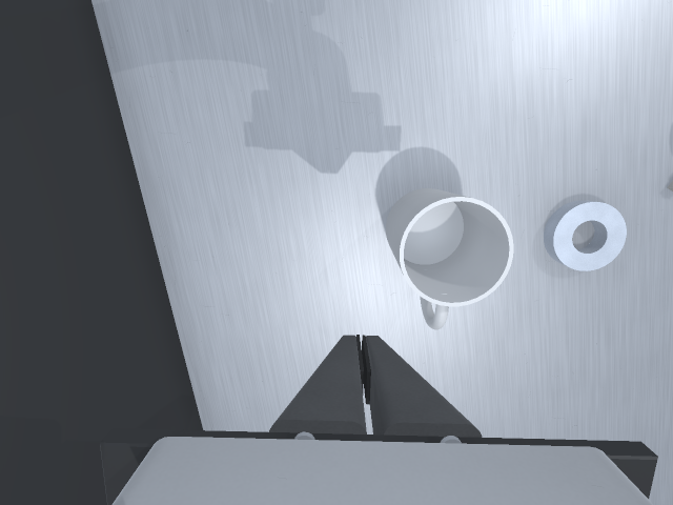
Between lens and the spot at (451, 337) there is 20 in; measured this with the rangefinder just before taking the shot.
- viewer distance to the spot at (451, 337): 20 in
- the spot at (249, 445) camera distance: 4 in
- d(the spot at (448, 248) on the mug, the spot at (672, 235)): 11 in
